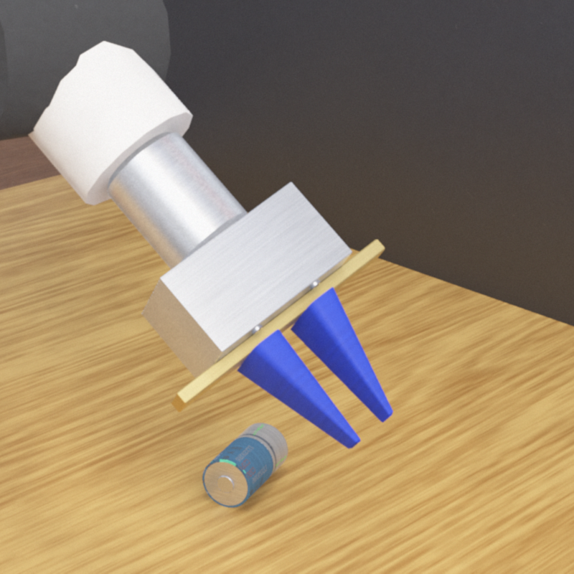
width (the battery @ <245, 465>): 1.3 inches
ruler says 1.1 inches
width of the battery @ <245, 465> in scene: 1.1 inches
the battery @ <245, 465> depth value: 33.5 inches
